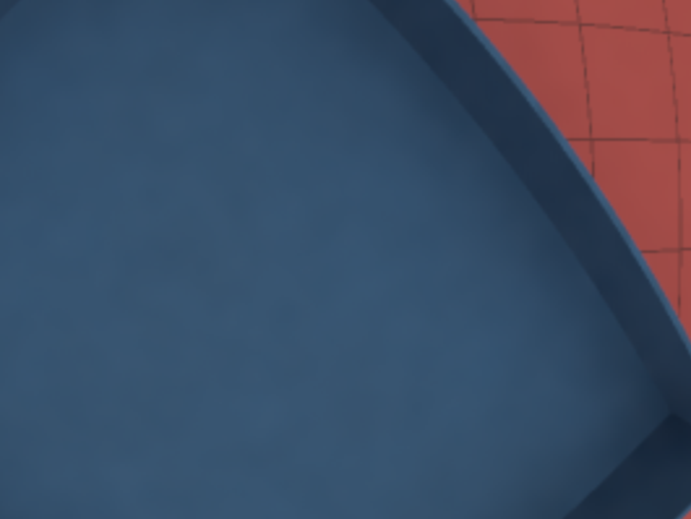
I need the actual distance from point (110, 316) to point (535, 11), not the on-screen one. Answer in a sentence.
Going straight from point (110, 316) to point (535, 11) covers 17.2 cm.
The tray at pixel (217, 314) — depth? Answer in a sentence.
The distance from the camera to the tray at pixel (217, 314) is 20.4 cm.
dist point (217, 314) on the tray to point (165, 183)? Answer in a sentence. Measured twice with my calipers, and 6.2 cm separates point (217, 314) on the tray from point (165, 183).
The Euclidean distance from point (217, 314) on the tray to point (165, 183) measures 6.2 cm.
